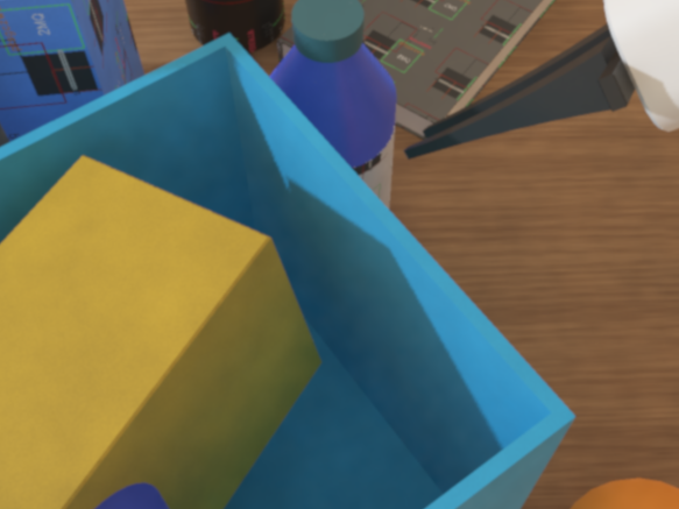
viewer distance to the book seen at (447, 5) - 57.3 cm.
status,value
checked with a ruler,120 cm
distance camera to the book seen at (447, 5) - 120 cm.
